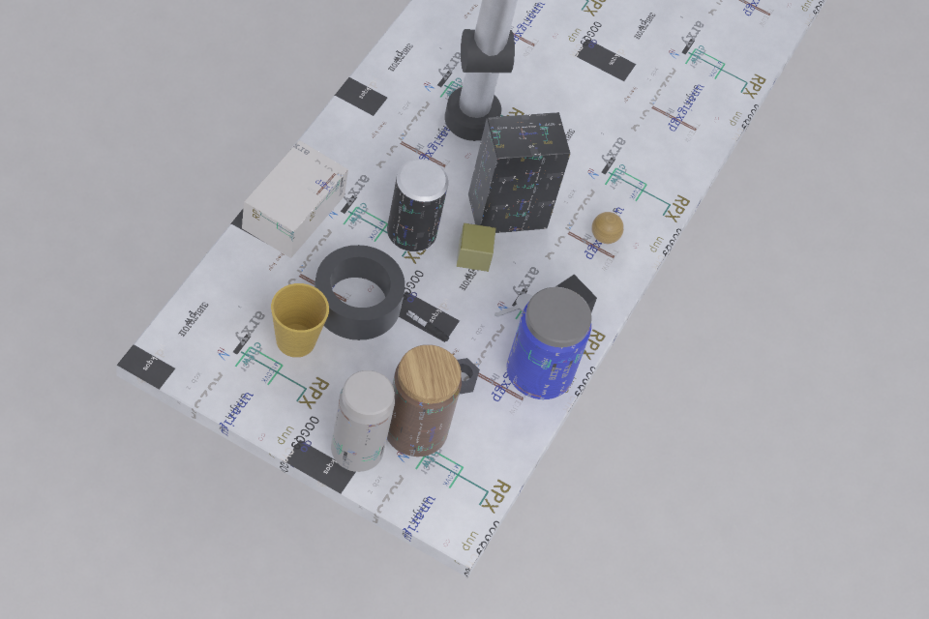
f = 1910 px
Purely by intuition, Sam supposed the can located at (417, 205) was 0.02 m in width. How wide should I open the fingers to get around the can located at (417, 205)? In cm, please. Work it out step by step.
Depth ≈ 242.4 cm
Edge pixels: (392, 199), (441, 211)
Apparent size = √((441 − 392)² + (211 − 199)²) = 50 px
True size = depth × apparent size / focal length = 242.4 × 50 / 1910 = 6.3 cm
